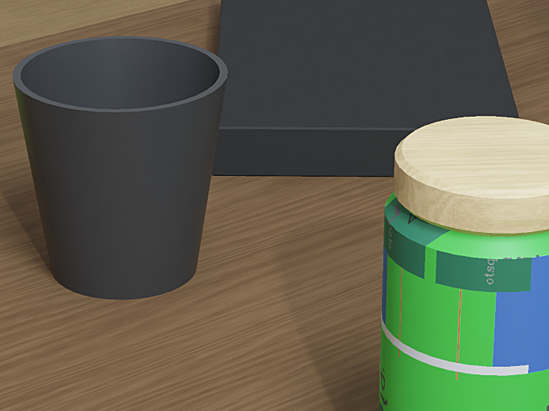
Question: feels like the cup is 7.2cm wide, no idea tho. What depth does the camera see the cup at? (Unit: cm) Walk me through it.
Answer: True size ≈ 6.8 cm
Opposite edges: (31, 168), (212, 168)
Apparent size = 212 − 31 = 181 px
Focal length ≈ 2170 px
Depth = focal length × true size ÷ apparent size = 2170 × 6.8 ÷ 181 = 81.5 cm
